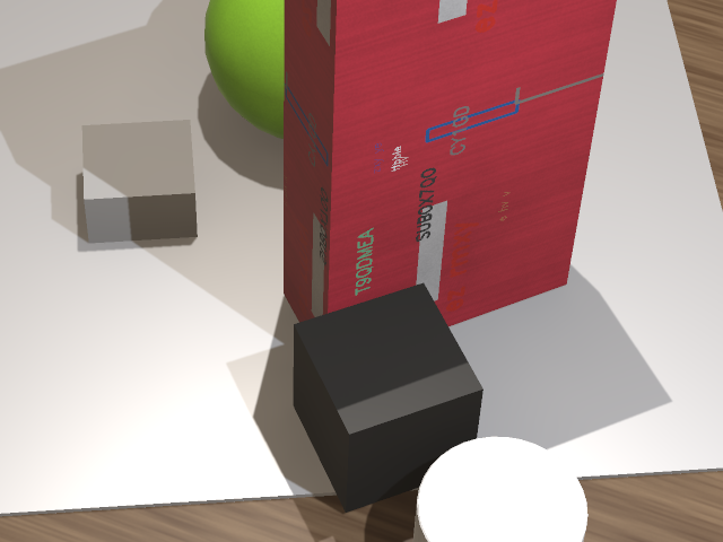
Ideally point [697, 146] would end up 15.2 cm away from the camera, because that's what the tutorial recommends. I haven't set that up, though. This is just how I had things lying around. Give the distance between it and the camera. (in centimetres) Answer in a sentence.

Along the camera's viewing axis, point [697, 146] is 72 cm out.

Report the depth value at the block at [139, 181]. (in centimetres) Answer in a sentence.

The range from the camera to the block at [139, 181] is 67.3 cm.

